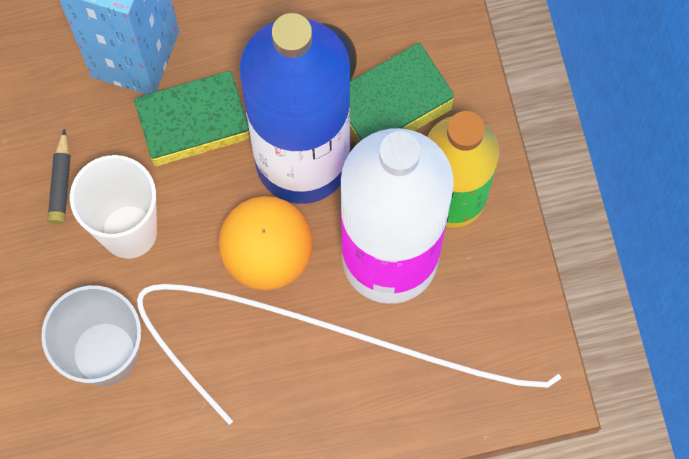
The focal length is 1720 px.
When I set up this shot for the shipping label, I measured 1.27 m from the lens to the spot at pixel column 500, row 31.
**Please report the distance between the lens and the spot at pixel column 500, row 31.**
1.27 m

